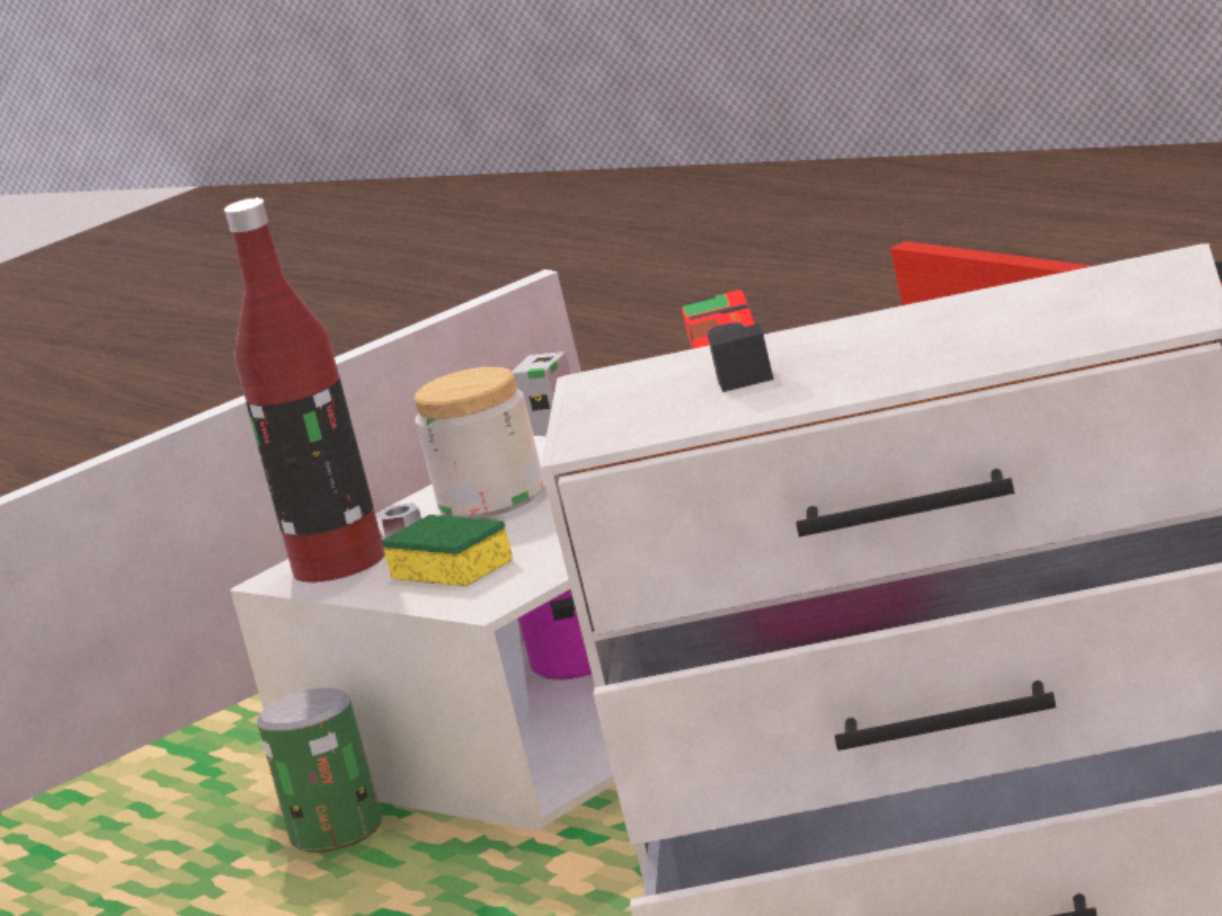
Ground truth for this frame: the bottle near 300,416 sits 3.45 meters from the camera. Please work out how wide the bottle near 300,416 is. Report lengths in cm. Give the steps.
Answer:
Depth ~ 345.0 cm (given)
Edges: (247, 401), (339, 376)
Apparent span = sqrt((339 - 247)**2 + (401 - 376)**2) = 95 px
Focal length ~ 4410 px
Real span = depth * apparent span / focal length = 345.0 * 95 / 4410 = 7.4 cm
